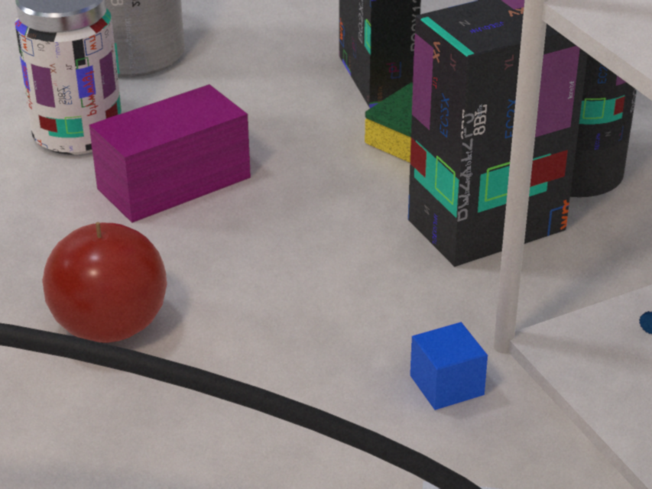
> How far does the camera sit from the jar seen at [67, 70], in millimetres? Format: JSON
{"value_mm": 985}
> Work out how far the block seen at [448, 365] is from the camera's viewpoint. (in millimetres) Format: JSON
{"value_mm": 789}
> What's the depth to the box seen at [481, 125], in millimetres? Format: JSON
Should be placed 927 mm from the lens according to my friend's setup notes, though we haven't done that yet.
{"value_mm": 859}
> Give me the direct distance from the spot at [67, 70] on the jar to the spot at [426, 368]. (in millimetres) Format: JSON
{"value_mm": 365}
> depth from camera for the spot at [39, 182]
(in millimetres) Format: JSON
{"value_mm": 1004}
